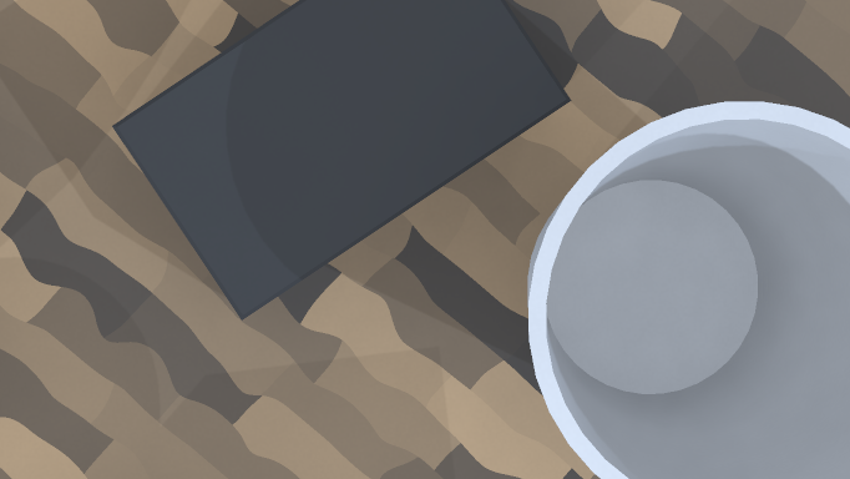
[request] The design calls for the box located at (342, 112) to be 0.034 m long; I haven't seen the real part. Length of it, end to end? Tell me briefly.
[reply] 0.076 m, roughly.
